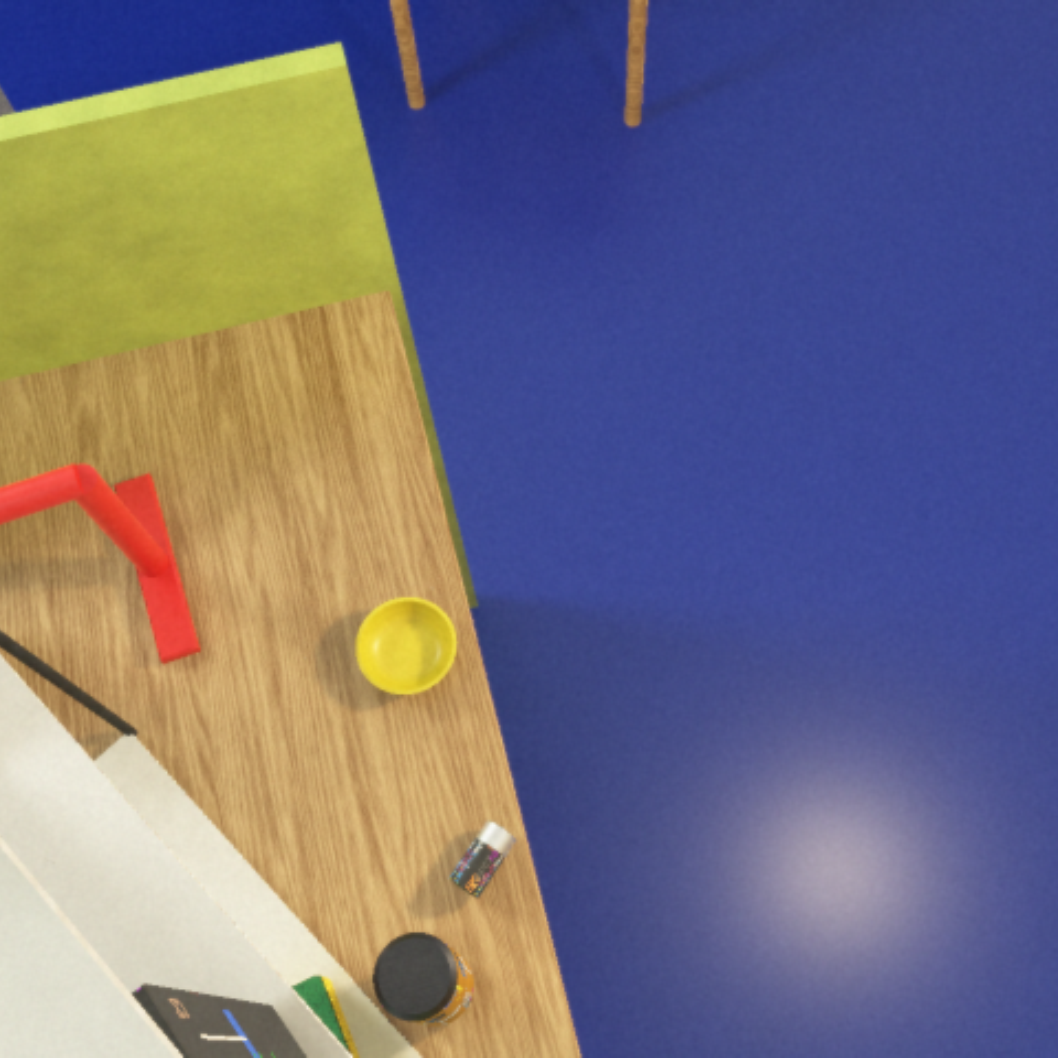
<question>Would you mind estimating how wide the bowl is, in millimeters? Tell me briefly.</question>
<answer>Measured across, the bowl comes to 77 millimeters.</answer>
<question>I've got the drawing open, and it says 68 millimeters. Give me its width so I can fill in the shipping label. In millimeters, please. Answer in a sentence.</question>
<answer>The physical width of the bowl comes out to 68 millimeters.</answer>
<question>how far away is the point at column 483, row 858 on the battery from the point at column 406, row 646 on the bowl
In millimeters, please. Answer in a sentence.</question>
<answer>Going straight from the point at column 406, row 646 on the bowl to the point at column 483, row 858 on the battery covers 159 millimeters.</answer>
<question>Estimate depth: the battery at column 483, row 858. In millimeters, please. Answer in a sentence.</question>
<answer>The depth of the battery at column 483, row 858 is 849 millimeters.</answer>
